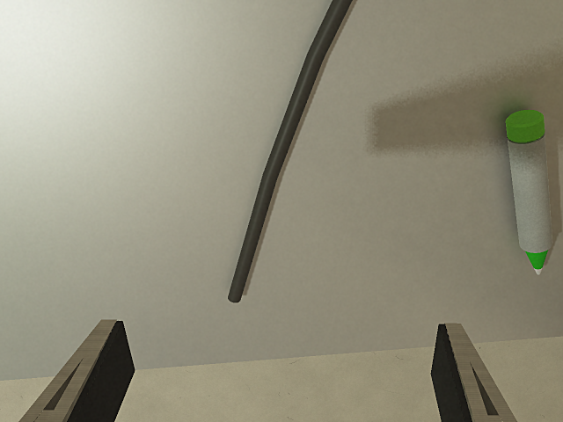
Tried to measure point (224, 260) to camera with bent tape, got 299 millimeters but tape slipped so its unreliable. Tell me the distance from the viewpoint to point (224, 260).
265 millimeters

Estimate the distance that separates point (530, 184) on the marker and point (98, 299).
219 millimeters

